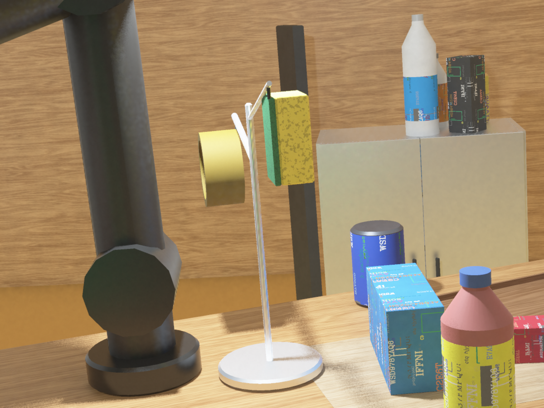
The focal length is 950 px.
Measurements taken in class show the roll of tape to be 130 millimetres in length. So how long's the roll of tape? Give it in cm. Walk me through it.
Real span = 13.0 cm (your figure)
Answer: 13.0 cm
